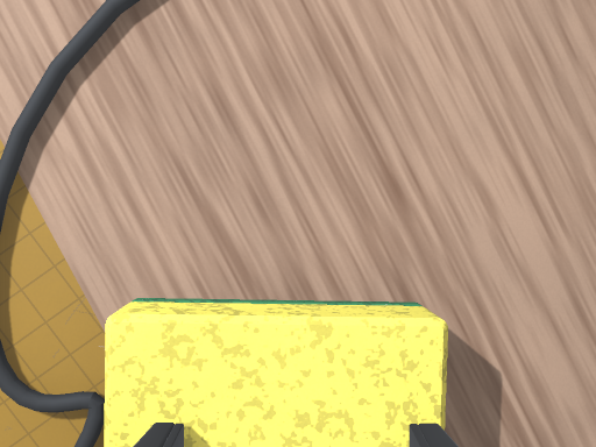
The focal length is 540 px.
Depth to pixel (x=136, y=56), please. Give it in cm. about 17.2 centimetres
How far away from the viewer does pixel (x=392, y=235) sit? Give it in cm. about 17.8 centimetres
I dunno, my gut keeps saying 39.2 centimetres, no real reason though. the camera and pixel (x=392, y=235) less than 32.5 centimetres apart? yes
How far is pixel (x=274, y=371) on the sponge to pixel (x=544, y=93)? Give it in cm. about 12.6 centimetres
